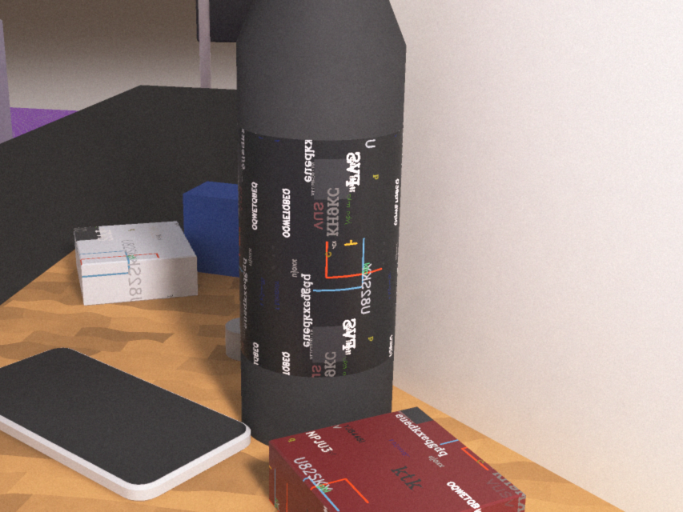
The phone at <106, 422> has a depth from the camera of 0.465 metres.
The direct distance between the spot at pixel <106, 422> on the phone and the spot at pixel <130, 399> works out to 0.025 metres.
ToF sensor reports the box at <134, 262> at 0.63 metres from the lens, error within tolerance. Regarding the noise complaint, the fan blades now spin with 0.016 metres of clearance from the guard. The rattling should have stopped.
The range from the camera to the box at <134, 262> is 0.63 metres.
